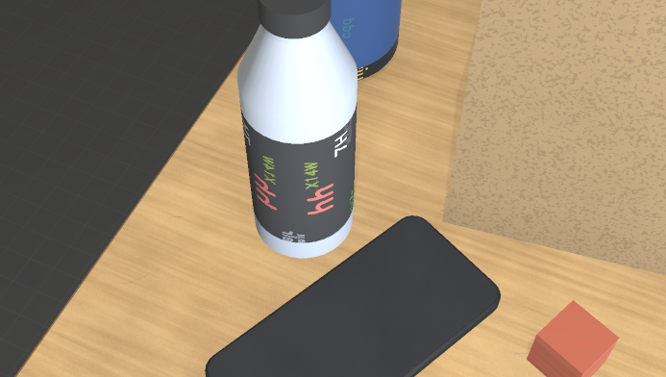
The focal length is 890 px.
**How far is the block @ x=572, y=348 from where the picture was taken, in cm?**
41.4 cm.

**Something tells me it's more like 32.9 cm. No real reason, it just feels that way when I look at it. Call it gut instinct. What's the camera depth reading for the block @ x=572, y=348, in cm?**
41.4 cm.

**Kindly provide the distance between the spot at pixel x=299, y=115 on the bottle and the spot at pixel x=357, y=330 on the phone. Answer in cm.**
11.9 cm.

